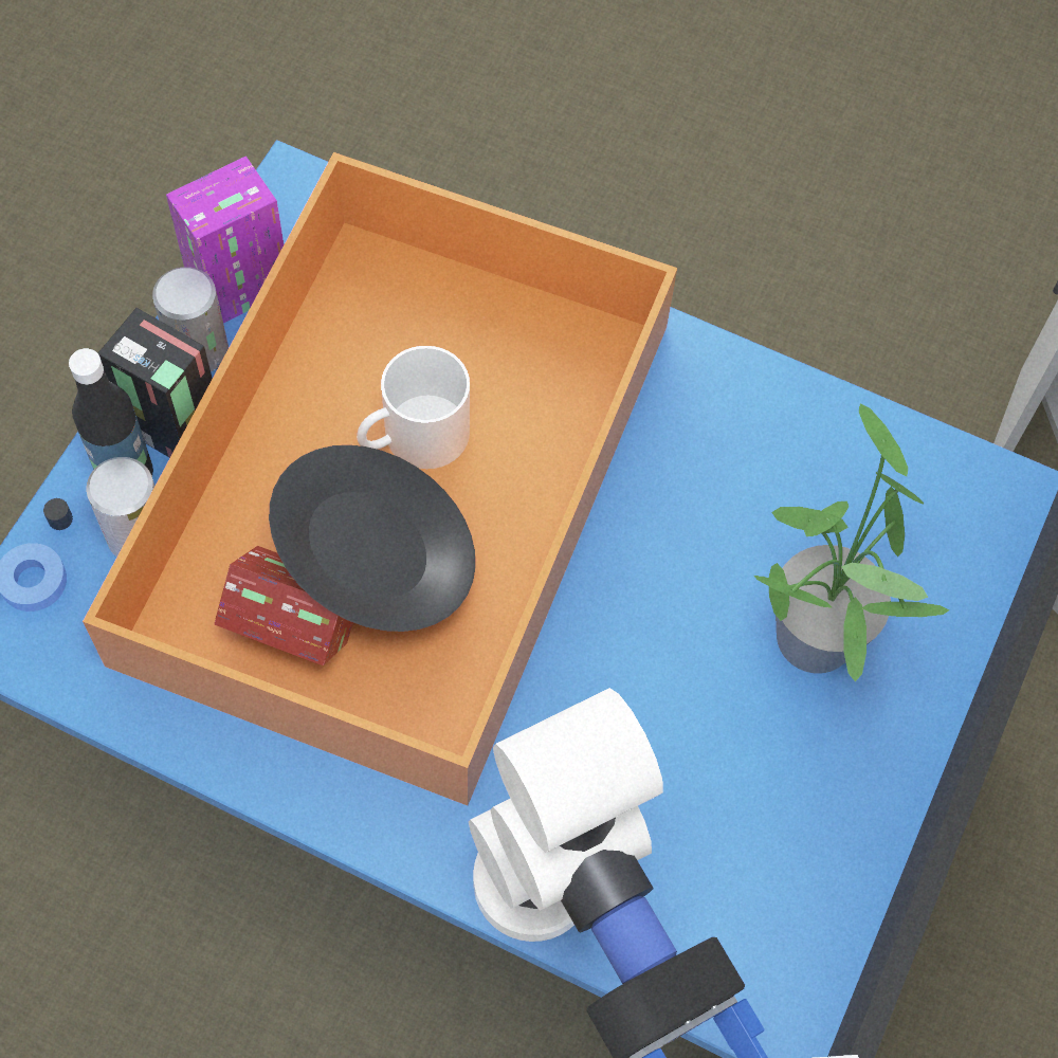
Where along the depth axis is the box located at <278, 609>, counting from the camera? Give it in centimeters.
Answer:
Approx. 183 cm.
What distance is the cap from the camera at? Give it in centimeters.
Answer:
Approx. 194 cm.
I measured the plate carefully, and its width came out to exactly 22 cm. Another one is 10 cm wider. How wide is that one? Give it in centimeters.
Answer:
32 cm.
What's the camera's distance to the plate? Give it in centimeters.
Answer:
Approx. 187 cm.
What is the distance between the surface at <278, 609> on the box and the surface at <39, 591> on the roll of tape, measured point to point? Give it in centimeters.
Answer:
Approx. 26 cm.
